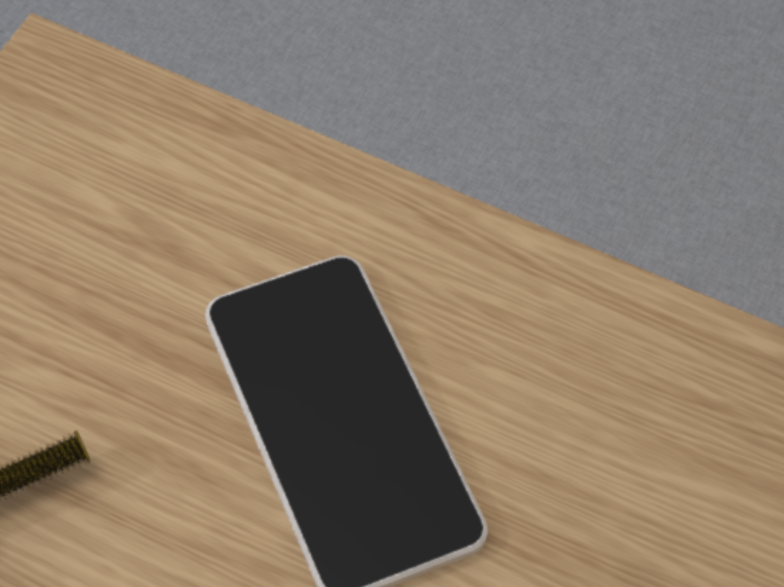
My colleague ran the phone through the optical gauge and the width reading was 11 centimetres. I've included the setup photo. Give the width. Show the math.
Actual size = 11.0 cm (as stated)
So the width is 11.0 cm.
